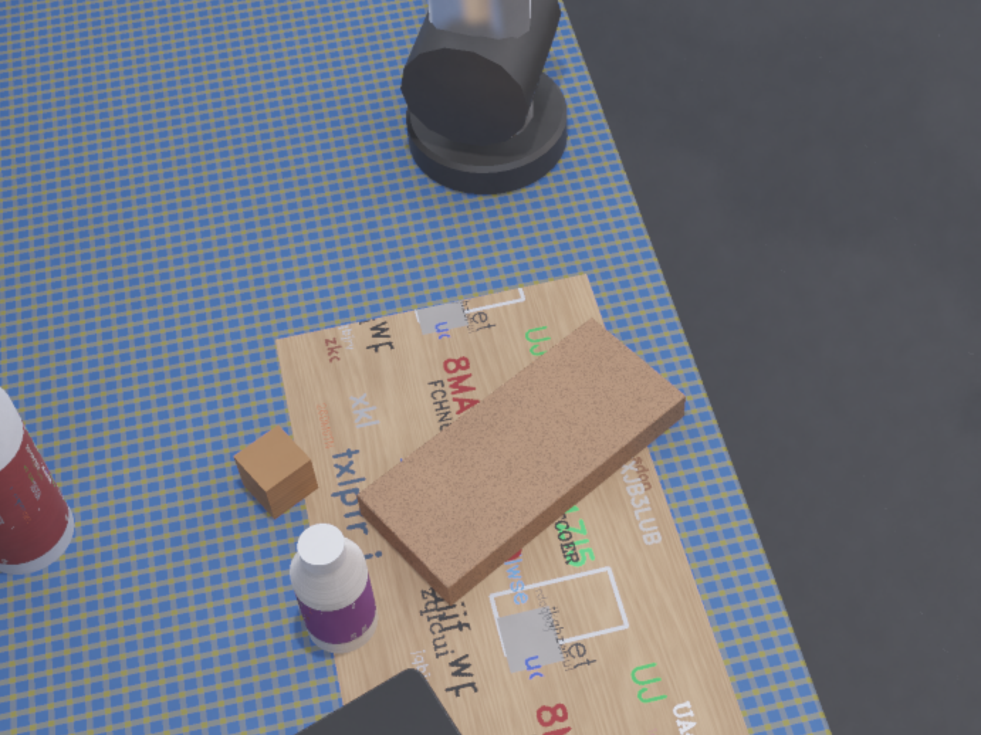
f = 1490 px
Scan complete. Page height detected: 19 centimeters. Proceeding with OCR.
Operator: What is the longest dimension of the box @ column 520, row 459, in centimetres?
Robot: 23.7
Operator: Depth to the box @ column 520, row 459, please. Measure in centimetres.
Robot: 108.5
